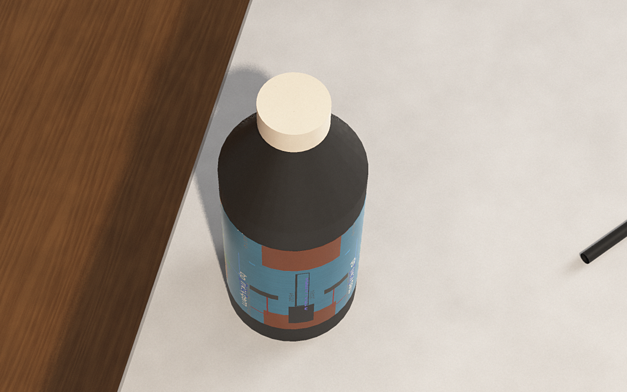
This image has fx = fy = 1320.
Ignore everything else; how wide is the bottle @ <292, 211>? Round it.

about 6 cm

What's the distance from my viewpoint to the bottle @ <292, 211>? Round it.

about 55 cm

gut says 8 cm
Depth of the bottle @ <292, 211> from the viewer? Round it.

about 55 cm

